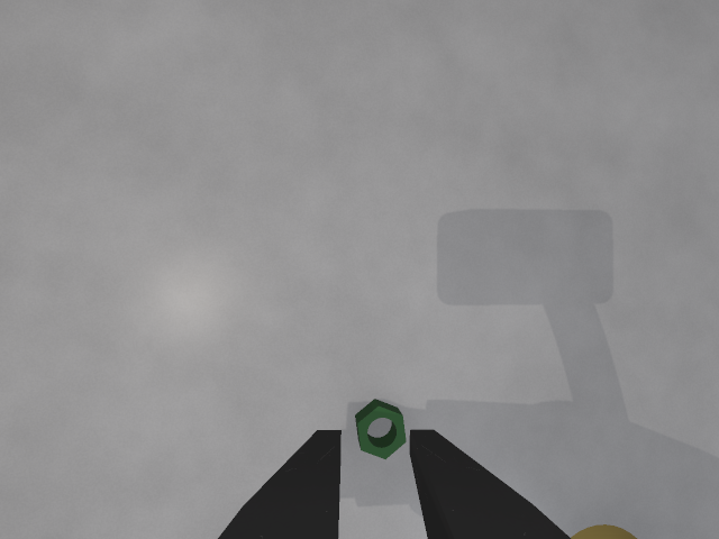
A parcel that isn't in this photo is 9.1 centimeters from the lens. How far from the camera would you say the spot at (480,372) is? Estimated at 17 centimeters.
